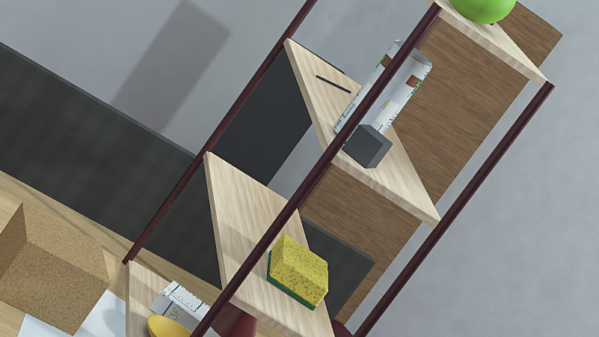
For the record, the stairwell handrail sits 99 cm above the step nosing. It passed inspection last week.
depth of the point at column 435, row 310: 525 cm.
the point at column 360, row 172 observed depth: 176 cm.
